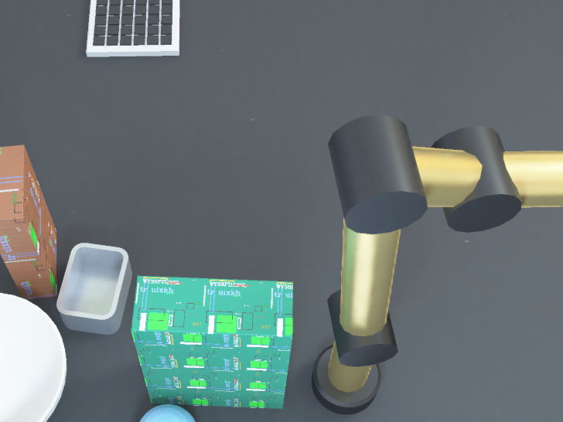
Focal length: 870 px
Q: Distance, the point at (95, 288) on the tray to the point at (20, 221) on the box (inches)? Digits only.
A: 7.4
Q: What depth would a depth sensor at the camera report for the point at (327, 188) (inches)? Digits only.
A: 44.6
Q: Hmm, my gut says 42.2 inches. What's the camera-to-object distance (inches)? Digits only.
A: 44.6
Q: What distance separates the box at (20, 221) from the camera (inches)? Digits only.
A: 34.7
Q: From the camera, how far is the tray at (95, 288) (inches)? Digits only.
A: 41.1
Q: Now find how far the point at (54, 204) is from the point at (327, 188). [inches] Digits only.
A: 13.9
